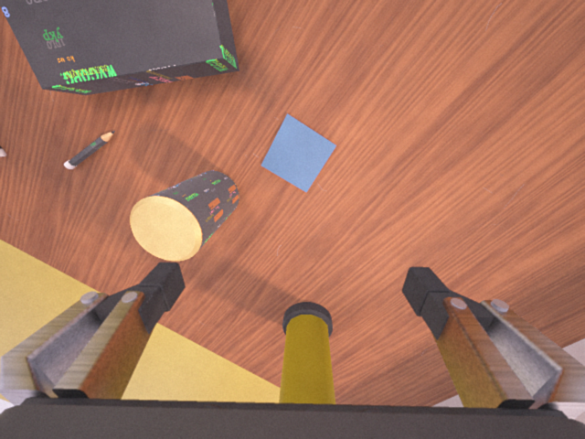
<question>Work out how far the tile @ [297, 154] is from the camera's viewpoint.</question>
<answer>0.26 meters</answer>
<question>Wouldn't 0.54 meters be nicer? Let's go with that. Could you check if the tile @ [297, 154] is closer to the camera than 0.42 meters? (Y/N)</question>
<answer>Y</answer>
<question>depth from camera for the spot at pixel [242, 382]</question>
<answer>2 meters</answer>
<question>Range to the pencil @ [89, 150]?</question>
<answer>0.27 meters</answer>
